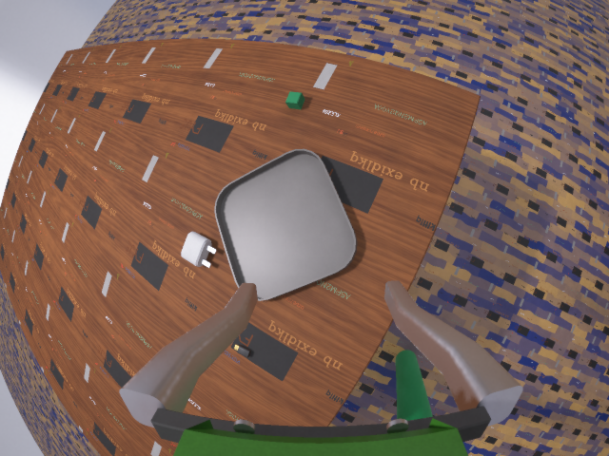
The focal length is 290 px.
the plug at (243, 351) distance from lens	36.7 centimeters
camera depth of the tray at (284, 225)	38.2 centimeters
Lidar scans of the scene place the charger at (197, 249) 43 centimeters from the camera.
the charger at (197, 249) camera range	43 centimeters
